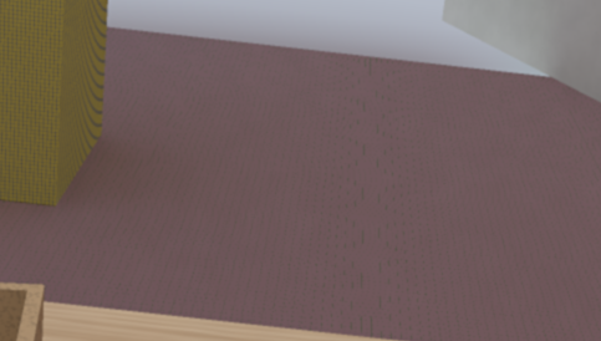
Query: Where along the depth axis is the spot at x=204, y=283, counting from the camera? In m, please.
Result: Roughly 2.96 metres from the viewpoint.
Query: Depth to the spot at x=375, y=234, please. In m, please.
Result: I'd estimate 3.35 metres.
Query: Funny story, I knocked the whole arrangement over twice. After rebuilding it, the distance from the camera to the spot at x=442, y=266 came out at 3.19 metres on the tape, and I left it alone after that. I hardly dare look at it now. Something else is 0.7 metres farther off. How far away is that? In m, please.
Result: It works out to 3.89 metres.
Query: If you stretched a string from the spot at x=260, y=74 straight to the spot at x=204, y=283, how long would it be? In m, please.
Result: I get 1.83 metres.
